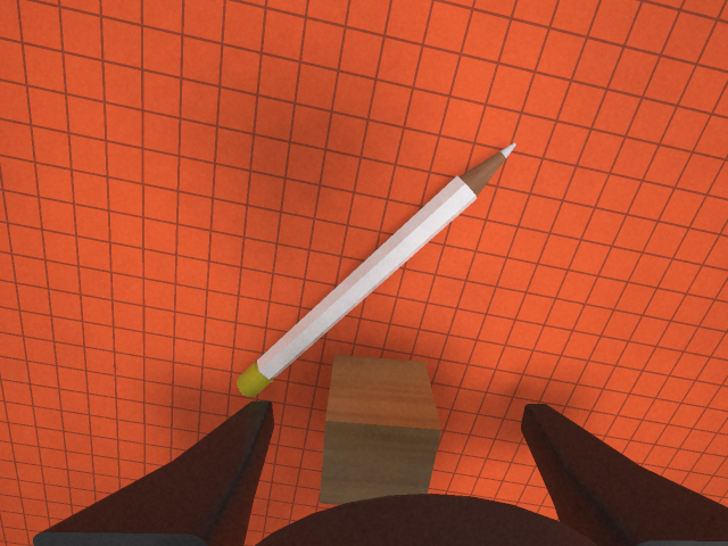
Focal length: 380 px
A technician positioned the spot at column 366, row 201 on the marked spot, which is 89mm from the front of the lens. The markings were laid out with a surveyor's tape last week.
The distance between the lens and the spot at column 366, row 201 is 89mm.
